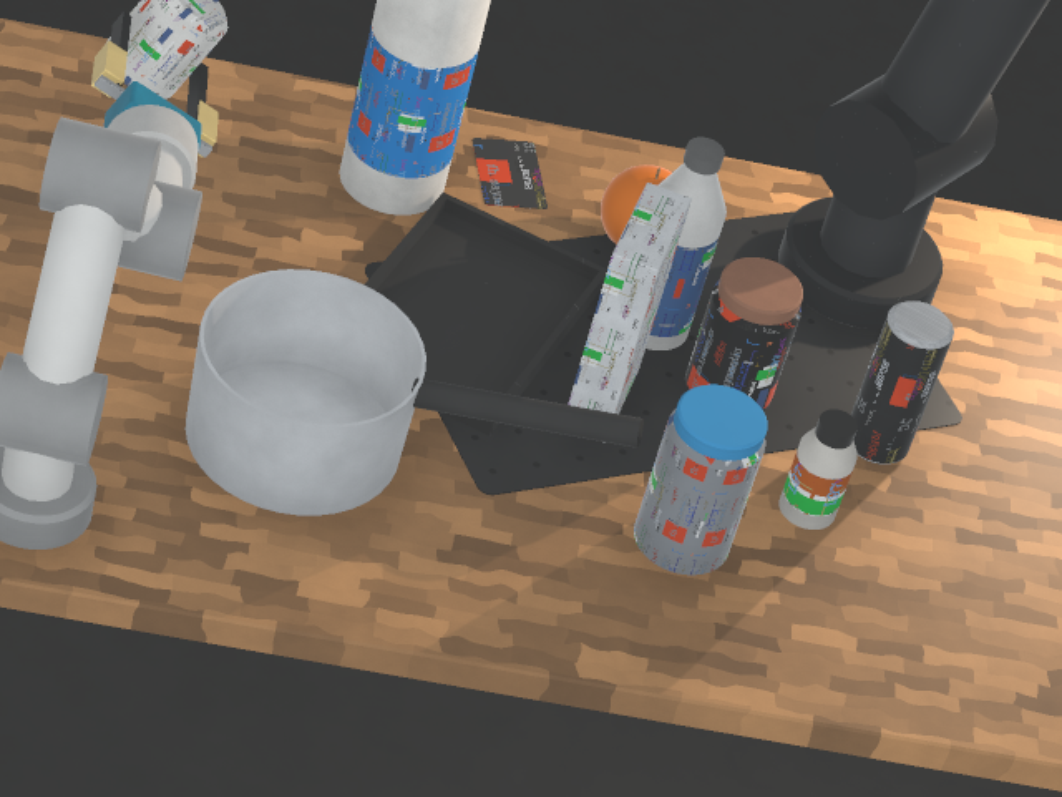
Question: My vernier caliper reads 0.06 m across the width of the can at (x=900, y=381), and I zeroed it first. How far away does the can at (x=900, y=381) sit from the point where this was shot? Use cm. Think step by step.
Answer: Physical size = 6.0 cm, as given
Edge pixels: (867, 370), (929, 394)
Size in pixels = √((929 - 867)² + (394 - 370)²) = 66 px
Focal length ≈ 3520 px
Distance = focal length · physical size / size in pixels = 3520 · 6.0 / 66 = 320.0 cm
